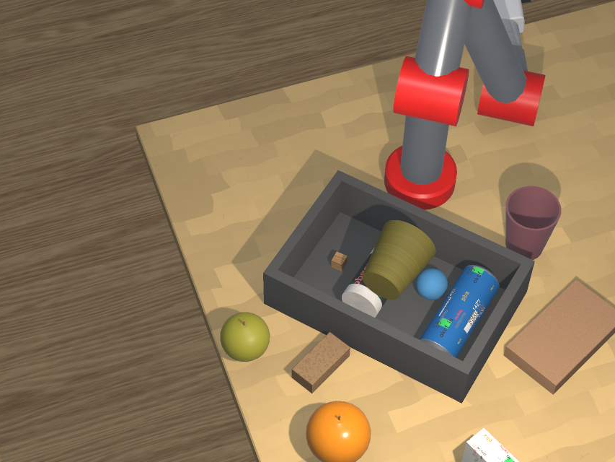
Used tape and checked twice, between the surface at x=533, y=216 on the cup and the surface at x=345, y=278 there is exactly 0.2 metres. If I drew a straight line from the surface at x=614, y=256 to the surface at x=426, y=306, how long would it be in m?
0.2 metres
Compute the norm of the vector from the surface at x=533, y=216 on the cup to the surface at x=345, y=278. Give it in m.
0.2 metres
